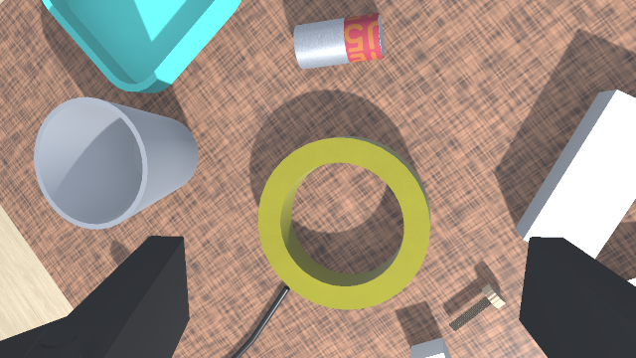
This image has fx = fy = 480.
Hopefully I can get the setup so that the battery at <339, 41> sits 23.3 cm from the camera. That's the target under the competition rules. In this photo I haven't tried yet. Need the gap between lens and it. 27.4 cm
